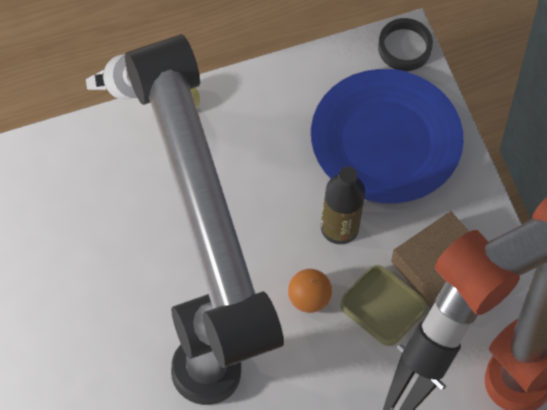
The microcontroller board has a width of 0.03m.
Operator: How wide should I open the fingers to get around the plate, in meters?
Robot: 0.26
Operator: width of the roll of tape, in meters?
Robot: 0.09
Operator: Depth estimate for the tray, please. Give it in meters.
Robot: 4.37
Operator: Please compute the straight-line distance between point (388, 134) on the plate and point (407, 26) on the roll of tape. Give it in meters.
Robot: 0.22
